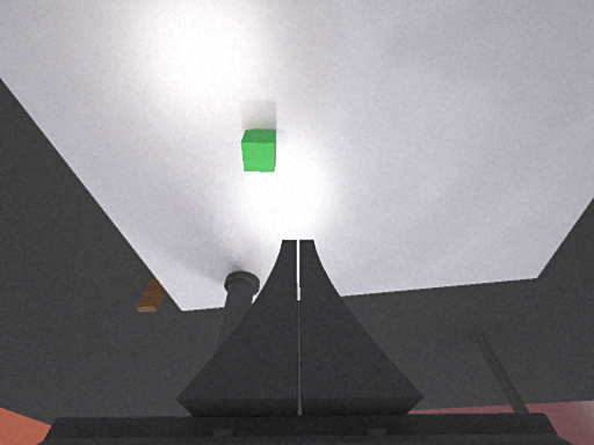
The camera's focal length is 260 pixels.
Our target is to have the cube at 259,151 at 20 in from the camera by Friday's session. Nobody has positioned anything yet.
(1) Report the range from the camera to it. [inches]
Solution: I'd say 15.3 in.
